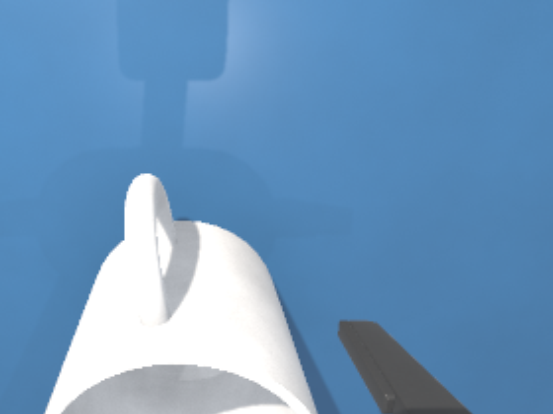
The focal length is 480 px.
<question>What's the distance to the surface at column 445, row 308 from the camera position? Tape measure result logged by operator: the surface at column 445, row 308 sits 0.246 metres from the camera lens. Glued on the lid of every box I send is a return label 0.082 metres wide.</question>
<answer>0.246 metres</answer>
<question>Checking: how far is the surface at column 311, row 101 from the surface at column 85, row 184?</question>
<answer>0.101 metres</answer>
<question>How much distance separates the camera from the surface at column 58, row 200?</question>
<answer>0.194 metres</answer>
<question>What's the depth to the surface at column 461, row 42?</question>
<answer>0.204 metres</answer>
